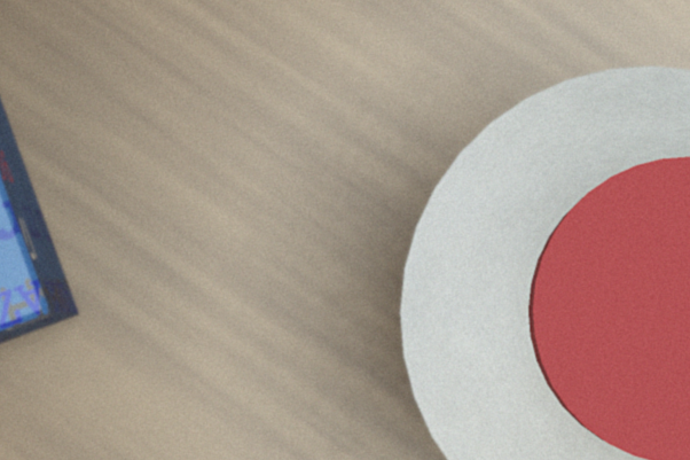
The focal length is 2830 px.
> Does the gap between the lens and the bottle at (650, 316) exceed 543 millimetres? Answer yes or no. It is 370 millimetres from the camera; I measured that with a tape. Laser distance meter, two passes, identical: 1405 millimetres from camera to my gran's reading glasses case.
No.
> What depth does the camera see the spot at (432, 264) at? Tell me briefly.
Depth: 426 millimetres.
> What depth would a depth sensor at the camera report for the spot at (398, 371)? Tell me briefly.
It's 576 millimetres away.
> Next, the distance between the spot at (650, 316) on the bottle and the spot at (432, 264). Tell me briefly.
I get 62 millimetres.
